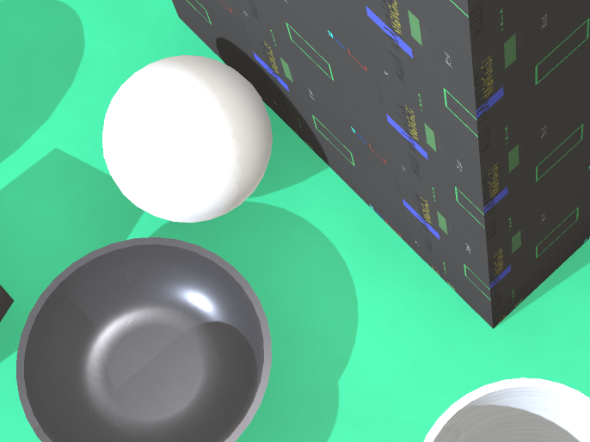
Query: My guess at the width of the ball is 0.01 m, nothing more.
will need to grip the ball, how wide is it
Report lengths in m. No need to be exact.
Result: Around 0.07 m across.
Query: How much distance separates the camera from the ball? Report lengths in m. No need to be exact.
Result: About 0.75 m.
